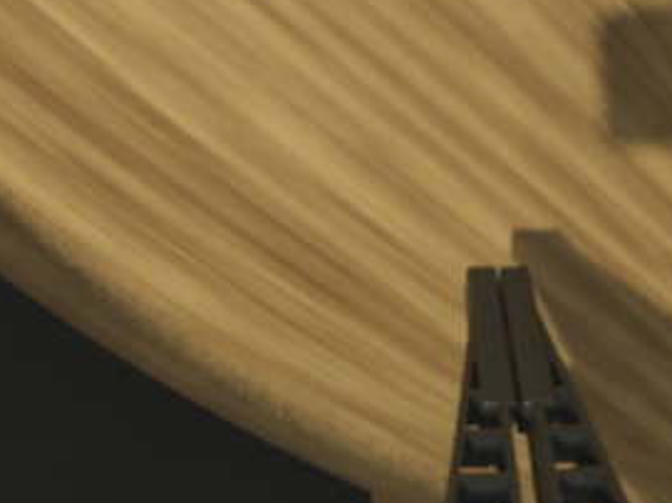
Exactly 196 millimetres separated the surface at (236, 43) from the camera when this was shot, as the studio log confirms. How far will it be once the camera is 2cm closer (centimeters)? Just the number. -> 17.6
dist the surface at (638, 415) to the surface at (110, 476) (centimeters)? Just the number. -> 50.3
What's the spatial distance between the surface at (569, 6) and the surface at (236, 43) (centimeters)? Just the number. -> 10.3
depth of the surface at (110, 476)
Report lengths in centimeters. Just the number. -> 60.9
